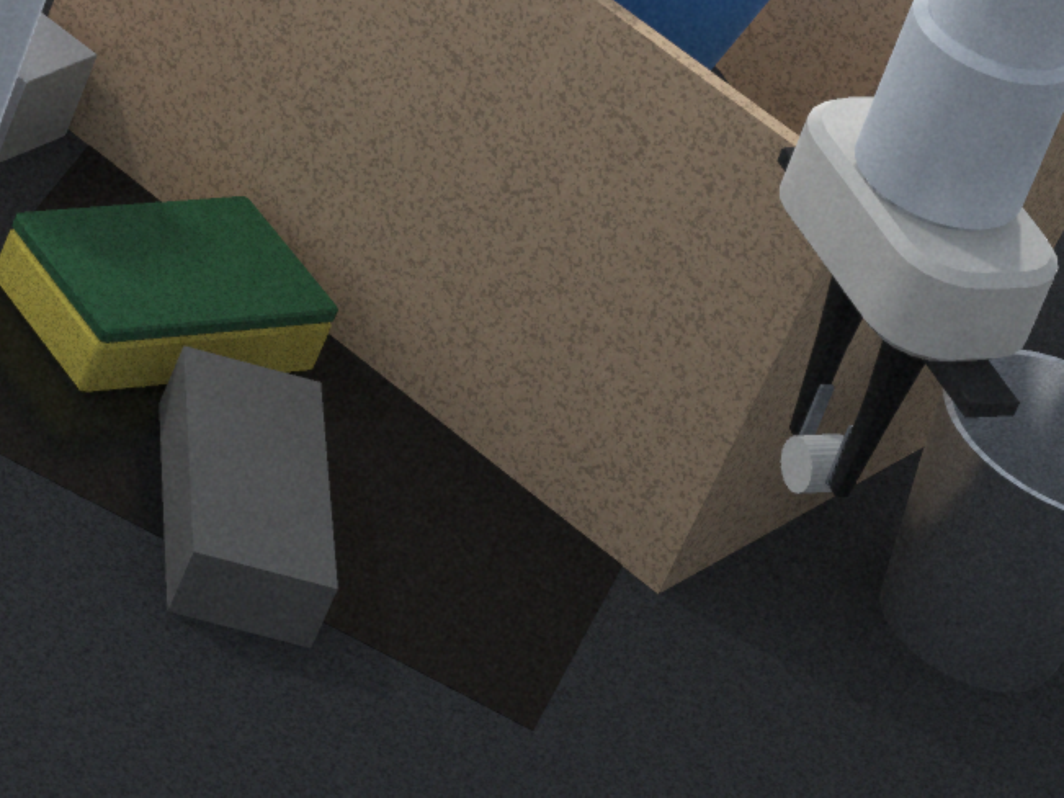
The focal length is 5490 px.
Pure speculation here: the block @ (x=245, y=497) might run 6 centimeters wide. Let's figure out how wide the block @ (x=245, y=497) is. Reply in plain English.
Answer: The width across the block @ (x=245, y=497) works out to 5 centimeters.
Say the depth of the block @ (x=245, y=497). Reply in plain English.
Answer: The depth of the block @ (x=245, y=497) is 175 centimeters.
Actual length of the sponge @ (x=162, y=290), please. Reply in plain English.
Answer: The true length of the sponge @ (x=162, y=290), not its pixel size, is 10 centimeters.
